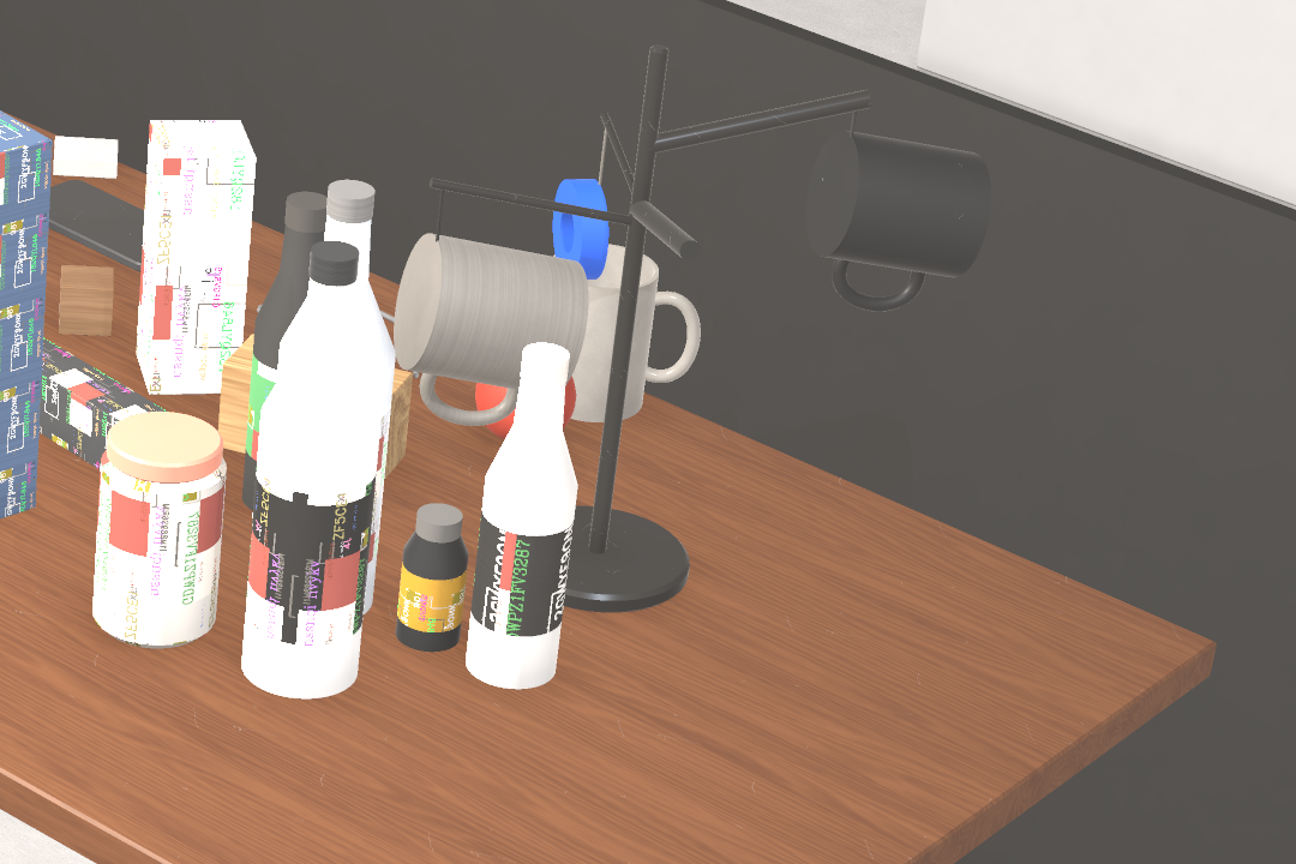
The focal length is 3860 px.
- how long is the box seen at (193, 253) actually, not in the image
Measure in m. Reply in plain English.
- Roughly 0.2 meters at its longest.
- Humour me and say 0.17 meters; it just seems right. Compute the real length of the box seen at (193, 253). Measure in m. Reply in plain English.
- That's around 0.2 meters.
